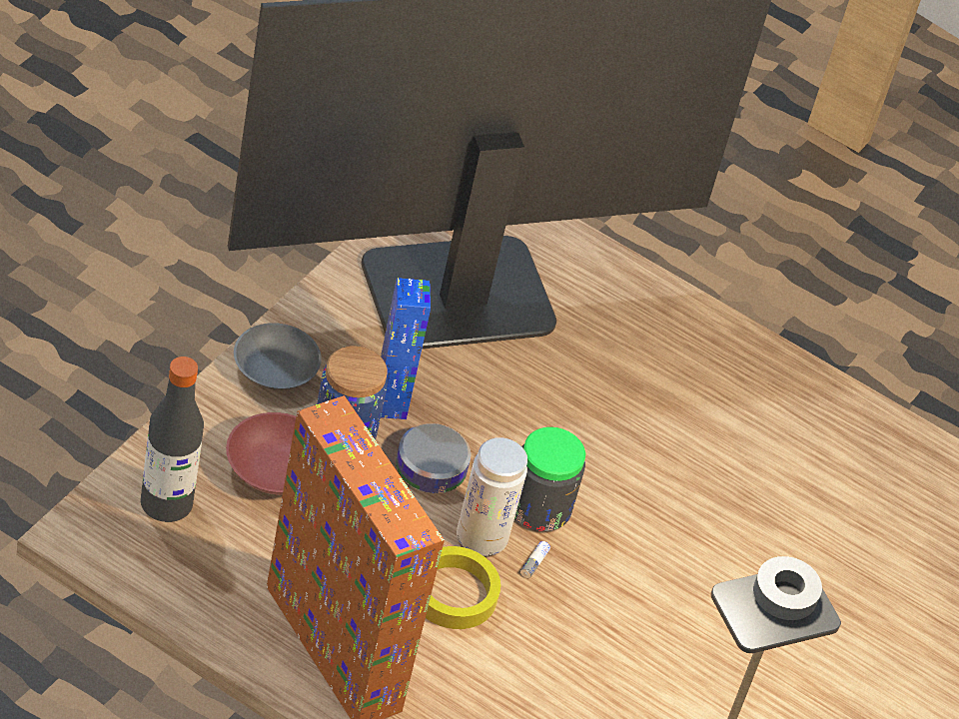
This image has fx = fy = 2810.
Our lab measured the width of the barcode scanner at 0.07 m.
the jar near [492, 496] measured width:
0.06 m.
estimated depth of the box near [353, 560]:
2.92 m.
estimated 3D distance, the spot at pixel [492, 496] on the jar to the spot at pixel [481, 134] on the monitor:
0.44 m.
